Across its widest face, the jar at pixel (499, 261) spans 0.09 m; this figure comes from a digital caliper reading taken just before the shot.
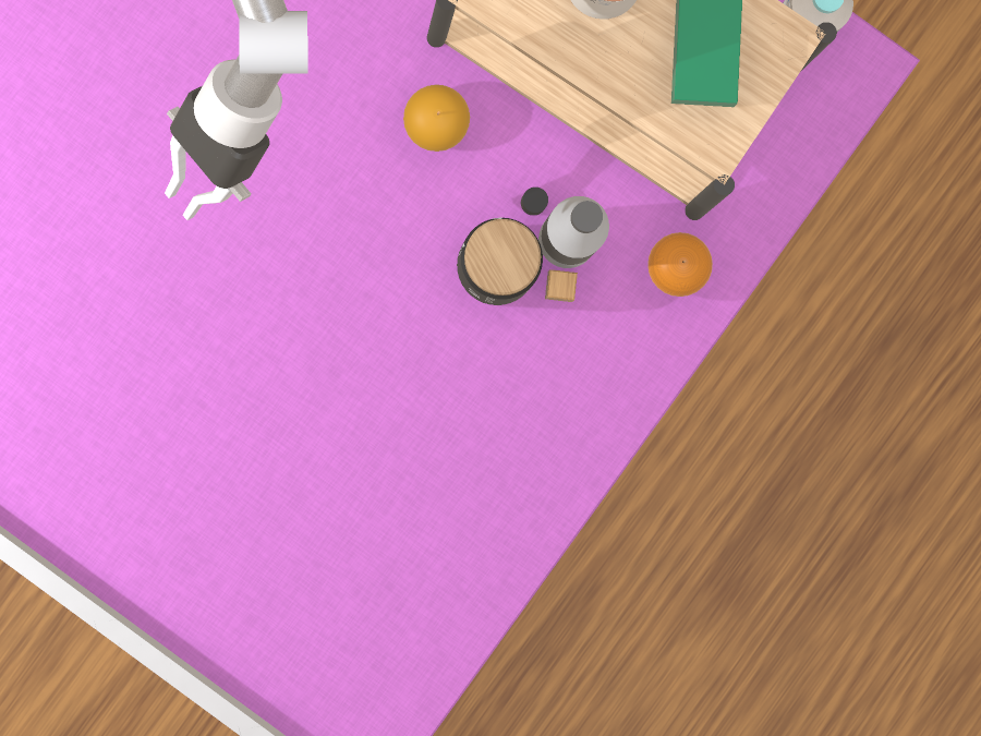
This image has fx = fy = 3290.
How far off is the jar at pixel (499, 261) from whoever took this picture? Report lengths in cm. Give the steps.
Physical size ≈ 9.0 cm (given)
Edge pixels: (468, 292), (530, 230)
Size in the image = √((530 - 468)² + (292 - 230)²) = 88 px
Depth = focal length × physical size / size in the image = 3290 × 9.0 / 88 = 336.5 cm
